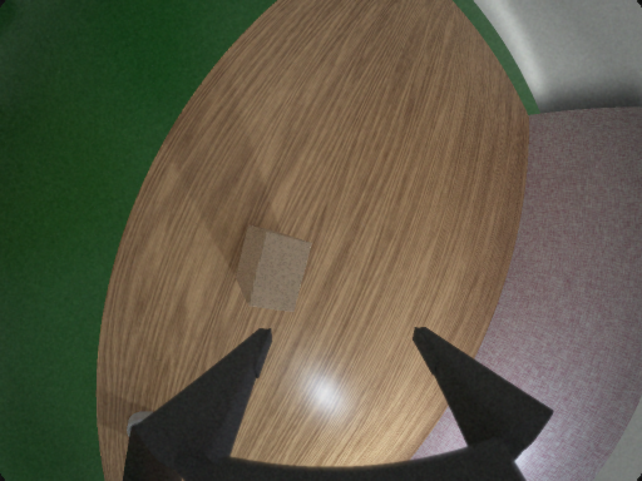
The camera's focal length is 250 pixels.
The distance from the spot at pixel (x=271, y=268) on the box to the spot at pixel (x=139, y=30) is 60 in.
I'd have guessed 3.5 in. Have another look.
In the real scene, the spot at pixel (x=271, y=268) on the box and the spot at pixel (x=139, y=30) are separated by 60 in, point to point.
